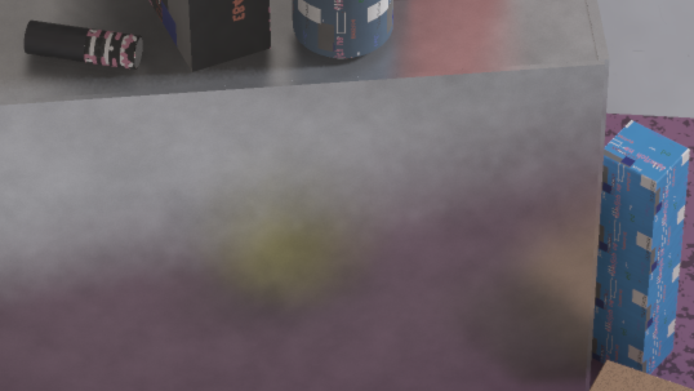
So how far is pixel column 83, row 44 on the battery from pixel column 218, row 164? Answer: 0.12 metres.
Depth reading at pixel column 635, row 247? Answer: 2.33 metres.
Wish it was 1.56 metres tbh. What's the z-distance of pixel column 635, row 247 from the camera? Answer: 2.33 metres.
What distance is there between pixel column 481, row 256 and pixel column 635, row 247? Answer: 0.1 metres.
